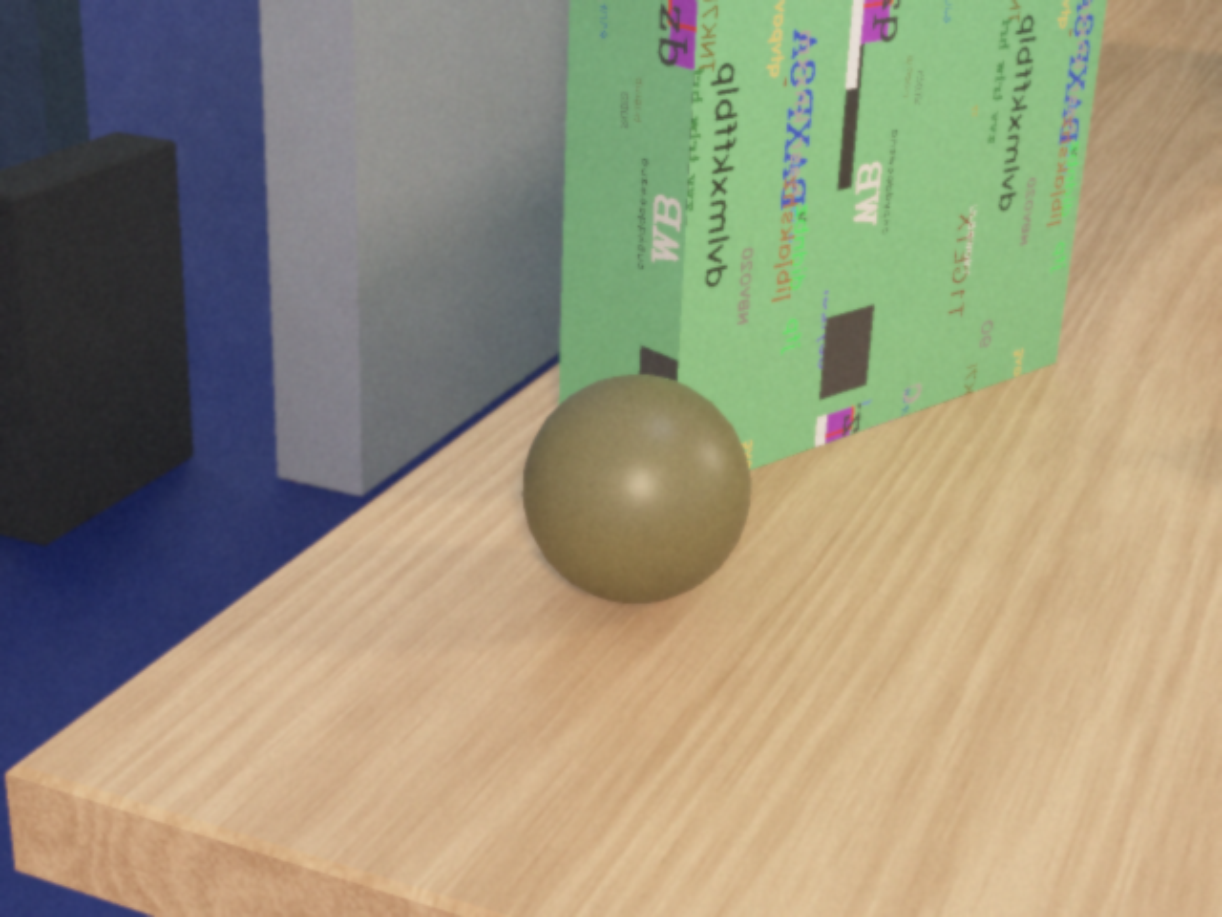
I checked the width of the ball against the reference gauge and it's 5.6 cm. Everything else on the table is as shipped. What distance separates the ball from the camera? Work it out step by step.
True size = 5.6 cm (your figure)
Opposite edges: (524, 489), (749, 489)
Apparent size = 749 - 524 = 225 px
Focal length: about 1890 px
Distance = focal length * true size / apparent size = 1890 * 5.6 / 225 = 47.0 cm
